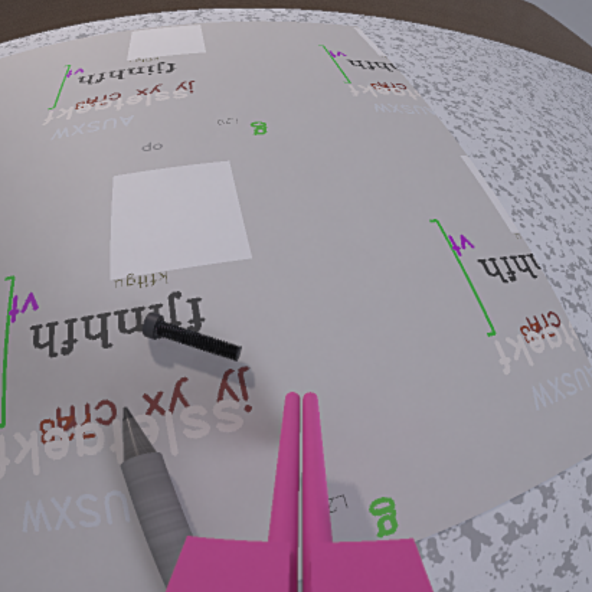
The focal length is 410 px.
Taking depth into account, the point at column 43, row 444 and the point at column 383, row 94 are 28 cm apart.
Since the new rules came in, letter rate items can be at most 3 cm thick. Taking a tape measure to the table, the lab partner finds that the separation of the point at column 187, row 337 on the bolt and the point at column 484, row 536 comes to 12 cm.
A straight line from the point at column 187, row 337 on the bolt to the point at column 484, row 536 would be 12 cm long.
